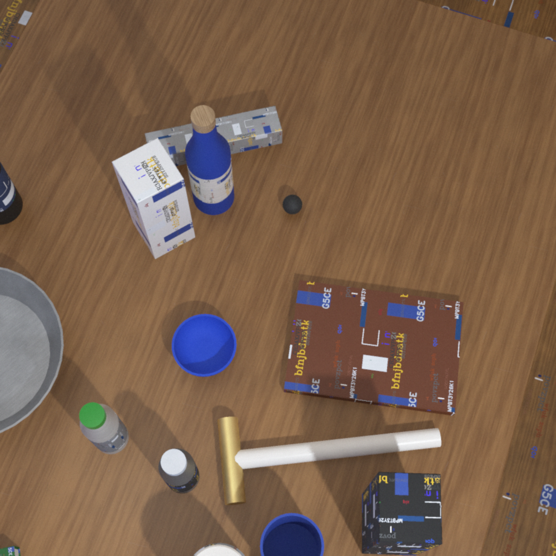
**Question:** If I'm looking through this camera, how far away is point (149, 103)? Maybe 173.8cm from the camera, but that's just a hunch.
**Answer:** ~140.2cm

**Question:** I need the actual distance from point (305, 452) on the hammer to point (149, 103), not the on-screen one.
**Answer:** ~57.9cm

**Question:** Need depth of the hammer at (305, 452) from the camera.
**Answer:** ~119.7cm

